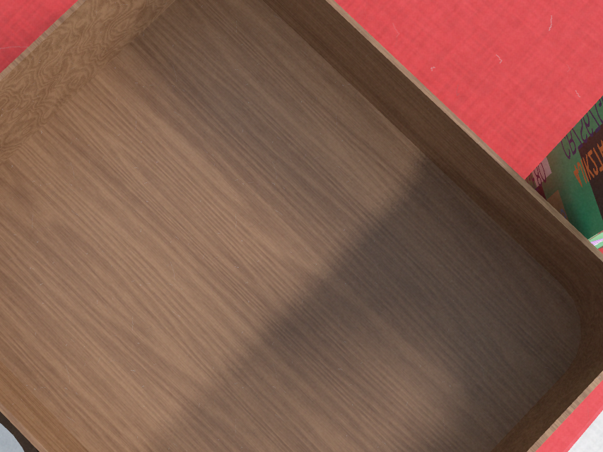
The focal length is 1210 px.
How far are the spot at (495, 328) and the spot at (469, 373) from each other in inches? 0.9 in
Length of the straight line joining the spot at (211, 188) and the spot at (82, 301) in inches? 3.1 in
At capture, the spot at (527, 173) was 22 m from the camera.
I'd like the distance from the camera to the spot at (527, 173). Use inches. That 22 m doesn't fit this picture. I'd estimate 22.2 in.
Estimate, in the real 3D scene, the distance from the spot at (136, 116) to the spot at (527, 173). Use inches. 7.2 in
